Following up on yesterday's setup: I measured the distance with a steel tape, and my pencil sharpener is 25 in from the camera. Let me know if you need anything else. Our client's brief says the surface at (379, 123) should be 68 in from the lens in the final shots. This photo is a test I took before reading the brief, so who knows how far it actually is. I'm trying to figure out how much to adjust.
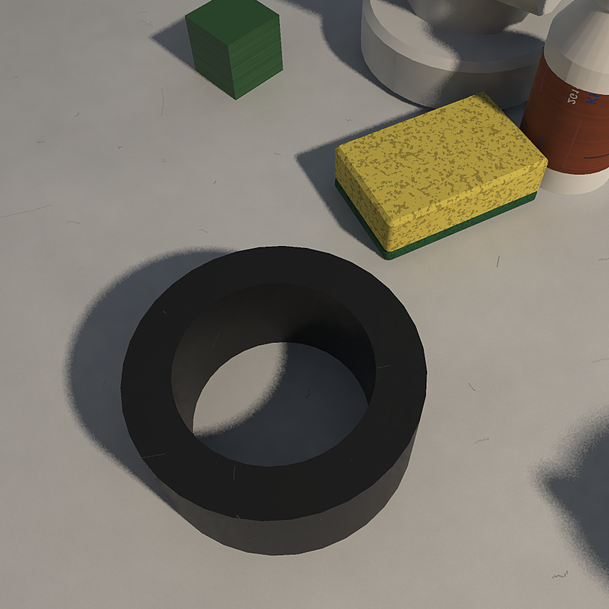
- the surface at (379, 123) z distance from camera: 16 in
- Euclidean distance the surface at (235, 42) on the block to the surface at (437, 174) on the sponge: 5 in
